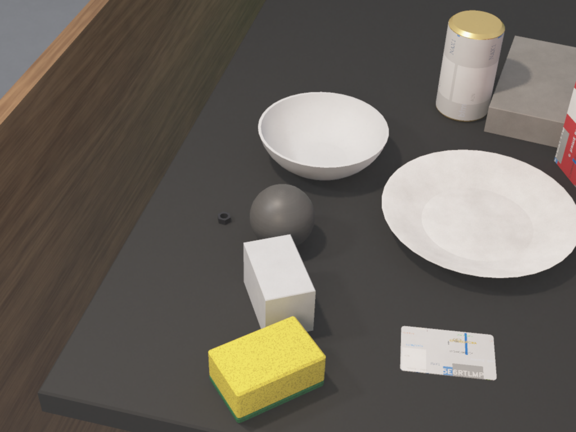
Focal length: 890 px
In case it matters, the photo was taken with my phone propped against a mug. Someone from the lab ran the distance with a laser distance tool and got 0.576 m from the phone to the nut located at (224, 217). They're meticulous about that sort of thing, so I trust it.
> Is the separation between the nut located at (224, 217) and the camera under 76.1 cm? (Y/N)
Y
